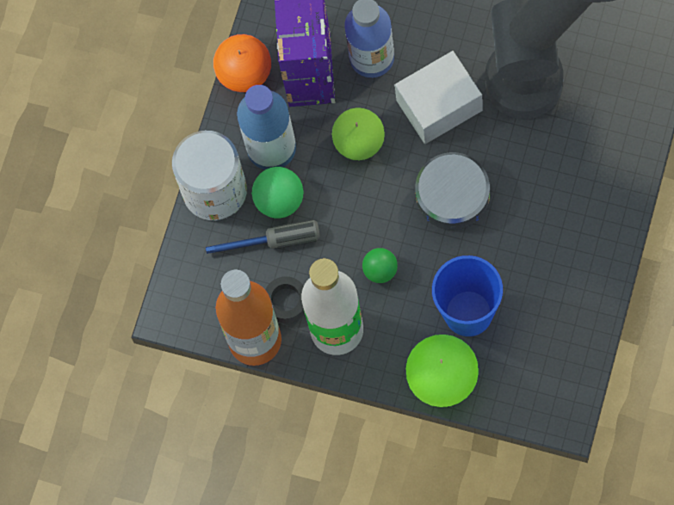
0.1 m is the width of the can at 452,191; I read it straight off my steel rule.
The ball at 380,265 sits 3.56 m from the camera.
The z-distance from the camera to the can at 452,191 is 3.6 m.
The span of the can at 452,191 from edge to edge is 0.1 m.
